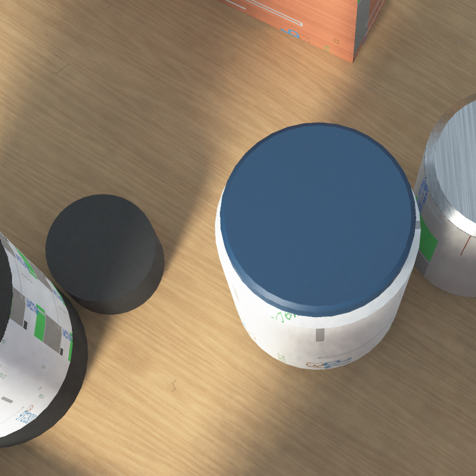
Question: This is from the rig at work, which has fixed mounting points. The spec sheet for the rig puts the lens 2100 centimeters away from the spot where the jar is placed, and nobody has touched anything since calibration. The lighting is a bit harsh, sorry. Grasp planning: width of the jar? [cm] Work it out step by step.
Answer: 2100 centimeters can't be right, so I'll go by the picture.
Depth ≈ 47.7 cm
Edge pixels: (216, 209), (408, 278)
Span in pixels = √((408 - 216)² + (278 - 209)²) = 204 px
Focal length ≈ 1230 px
True span = depth · span in pixels / focal length = 47.7 · 204 / 1230 = 7.9 cm
